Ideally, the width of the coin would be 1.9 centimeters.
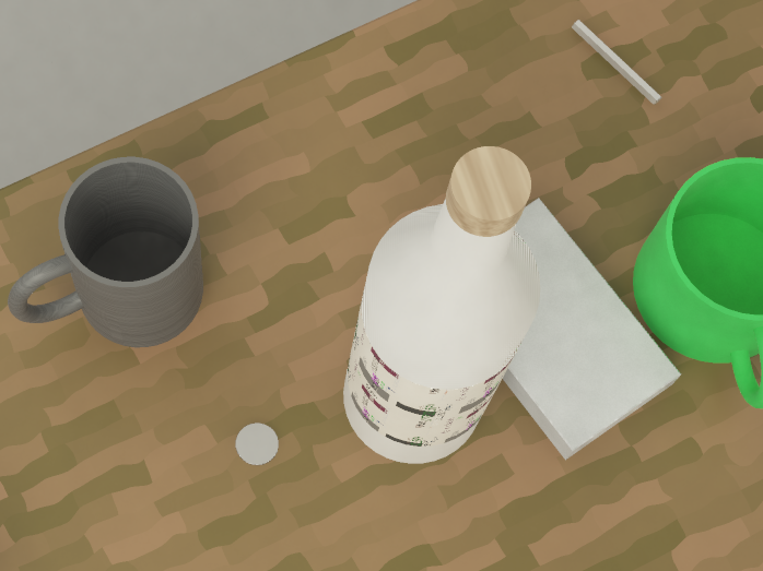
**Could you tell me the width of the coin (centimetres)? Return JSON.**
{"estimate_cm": 2.3}

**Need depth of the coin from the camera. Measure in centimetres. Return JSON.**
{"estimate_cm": 89.7}

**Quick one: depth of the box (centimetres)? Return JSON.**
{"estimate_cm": 89.2}

